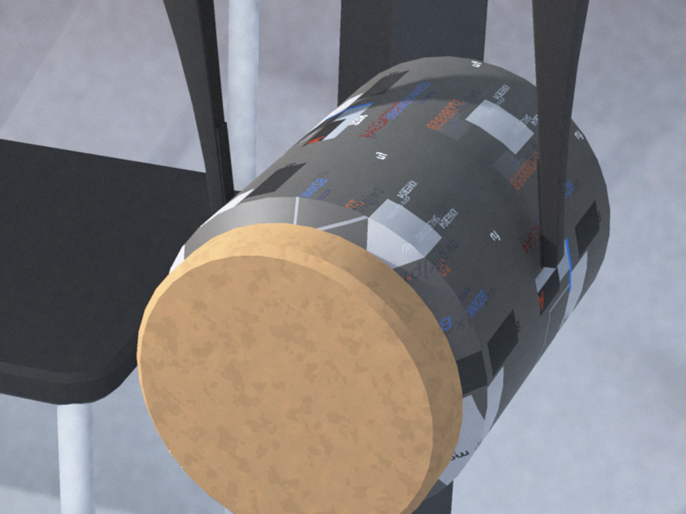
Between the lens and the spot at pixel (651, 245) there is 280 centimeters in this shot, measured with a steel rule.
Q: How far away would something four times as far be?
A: That would be 1120 centimeters.
